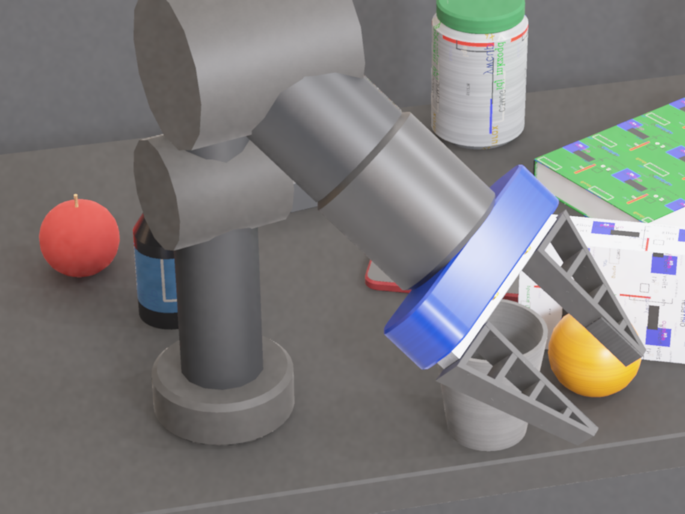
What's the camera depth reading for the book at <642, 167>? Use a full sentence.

Measured from the camera, the book at <642, 167> is 172.7 centimeters away.

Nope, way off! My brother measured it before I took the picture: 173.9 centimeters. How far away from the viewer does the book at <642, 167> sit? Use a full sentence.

The z-distance from the camera to the book at <642, 167> is 173.9 centimeters.

